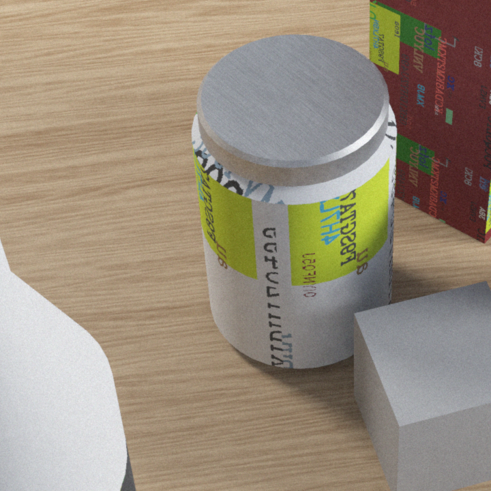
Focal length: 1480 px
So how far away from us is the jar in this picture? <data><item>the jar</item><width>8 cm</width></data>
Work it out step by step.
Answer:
True span ≈ 8.0 cm (your figure)
Edge pixels: (198, 198), (393, 204)
Span in pixels = sqrt((393 - 198)^2 + (204 - 198)^2) = 195 px
Distance = focal length * true span / span in pixels = 1480 * 8.0 / 195 = 60.7 cm
